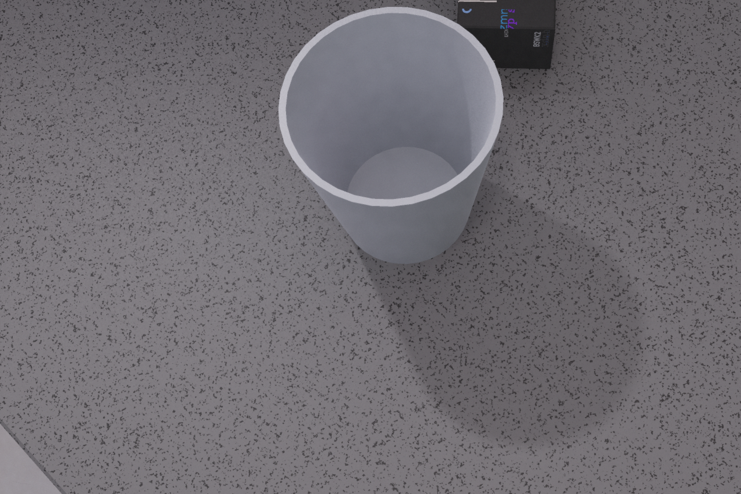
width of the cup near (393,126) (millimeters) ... 90
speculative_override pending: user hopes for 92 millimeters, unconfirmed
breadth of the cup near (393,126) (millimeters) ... 90
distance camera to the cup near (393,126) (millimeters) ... 519
